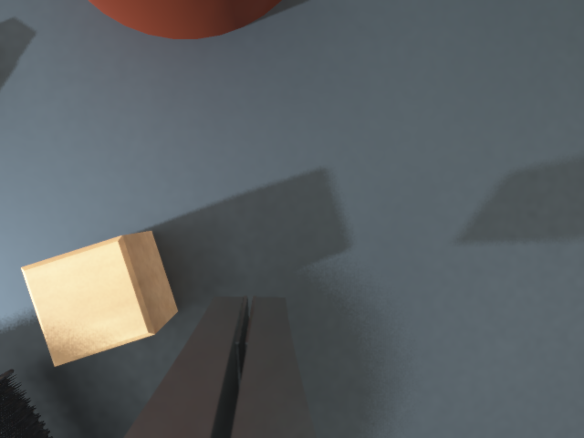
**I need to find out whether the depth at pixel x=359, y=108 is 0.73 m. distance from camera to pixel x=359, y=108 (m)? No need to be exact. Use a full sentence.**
Pixel x=359, y=108 is at a depth of 0.13 m.

